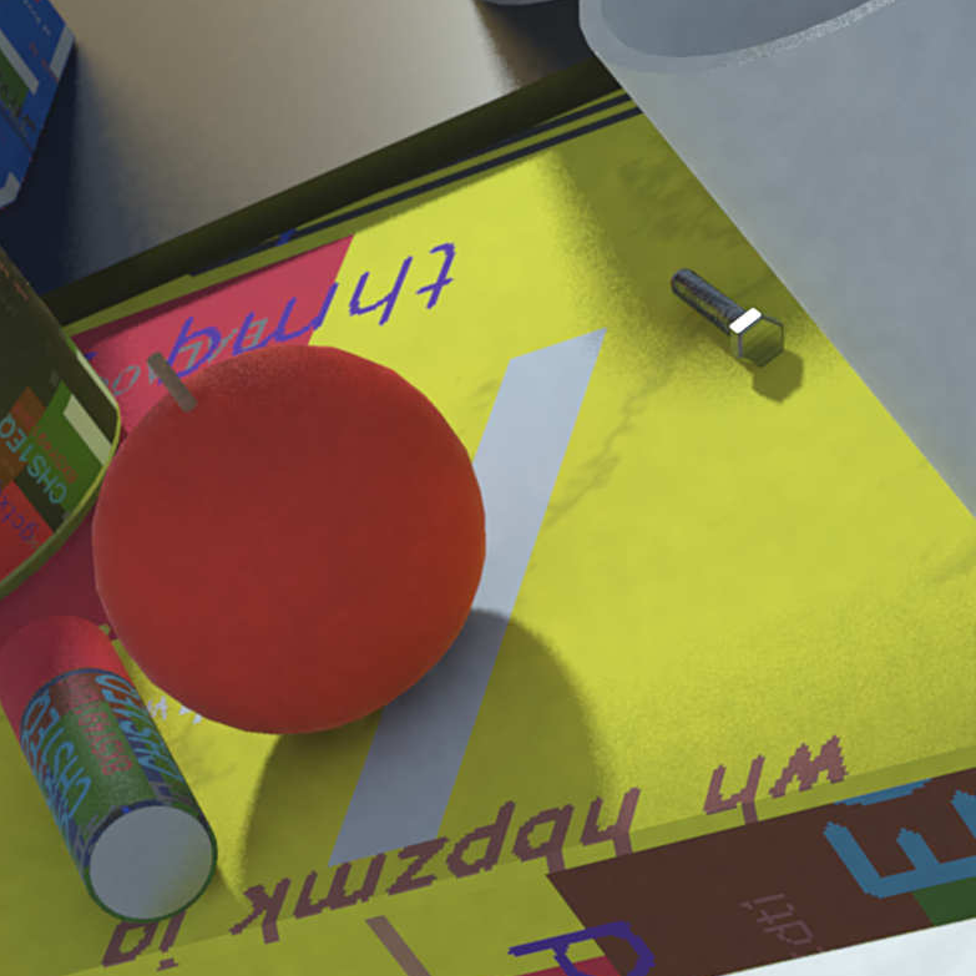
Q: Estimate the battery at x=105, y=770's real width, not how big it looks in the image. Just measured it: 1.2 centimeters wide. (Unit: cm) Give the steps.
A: Physical size = 1.2 cm (as stated)
Answer: 1.2 cm
